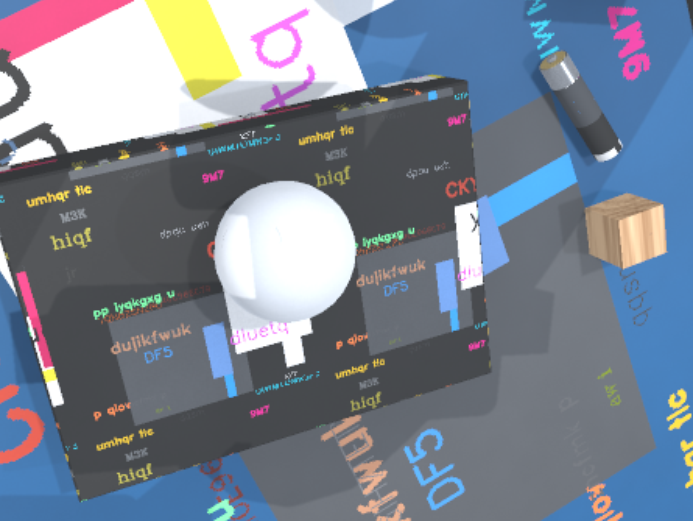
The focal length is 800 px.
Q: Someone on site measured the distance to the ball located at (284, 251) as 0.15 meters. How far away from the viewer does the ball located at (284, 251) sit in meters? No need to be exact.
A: 0.15 meters
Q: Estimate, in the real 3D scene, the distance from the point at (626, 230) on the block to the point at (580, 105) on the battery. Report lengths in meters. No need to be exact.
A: roughly 0.04 meters
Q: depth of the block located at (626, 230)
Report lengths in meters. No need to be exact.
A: roughly 0.22 meters
